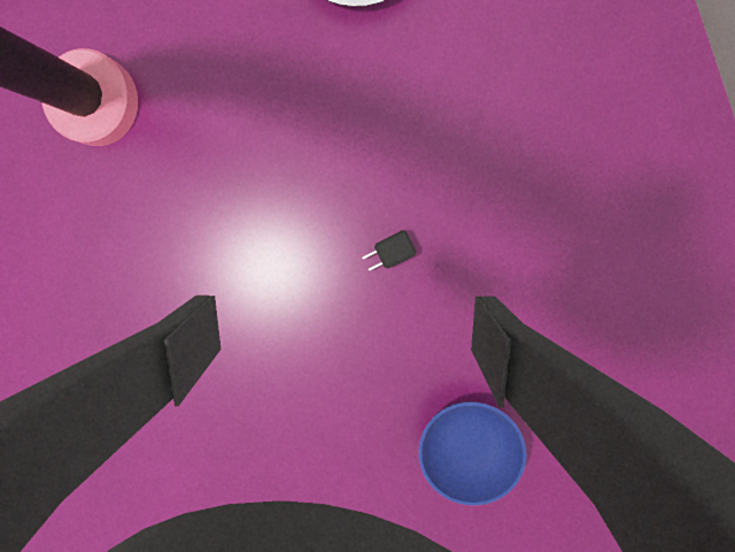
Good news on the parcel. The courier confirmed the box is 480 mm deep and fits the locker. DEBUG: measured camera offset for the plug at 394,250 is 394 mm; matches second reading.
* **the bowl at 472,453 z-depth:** 417 mm
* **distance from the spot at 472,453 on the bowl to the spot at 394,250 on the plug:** 219 mm
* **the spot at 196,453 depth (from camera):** 445 mm
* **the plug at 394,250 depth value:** 394 mm
